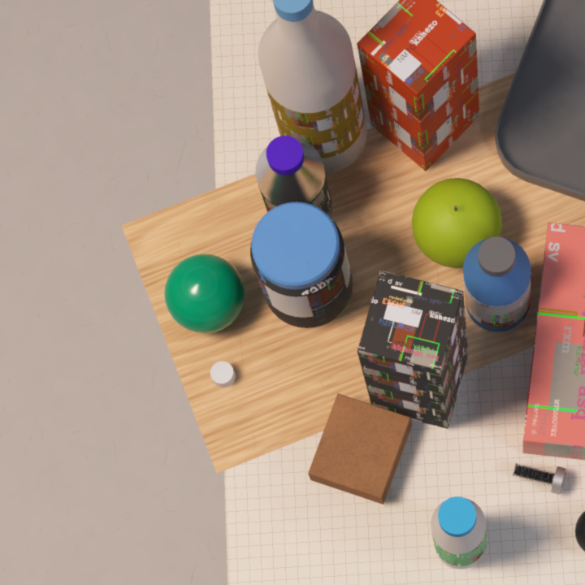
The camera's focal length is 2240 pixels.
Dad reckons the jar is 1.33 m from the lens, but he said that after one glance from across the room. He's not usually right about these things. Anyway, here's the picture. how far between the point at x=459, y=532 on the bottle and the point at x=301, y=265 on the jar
~0.25 m.
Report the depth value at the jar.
~1.81 m.
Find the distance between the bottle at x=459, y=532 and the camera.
~1.75 m.
